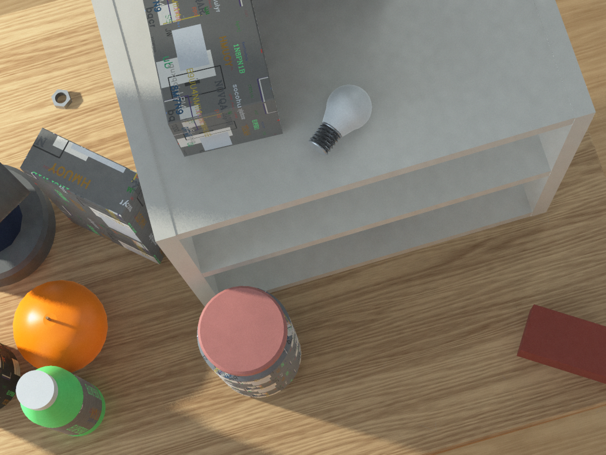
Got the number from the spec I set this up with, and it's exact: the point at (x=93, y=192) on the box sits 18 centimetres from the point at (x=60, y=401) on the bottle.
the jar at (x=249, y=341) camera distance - 109 centimetres.
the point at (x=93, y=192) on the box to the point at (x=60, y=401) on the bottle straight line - 18 centimetres.
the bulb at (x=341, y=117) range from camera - 95 centimetres.
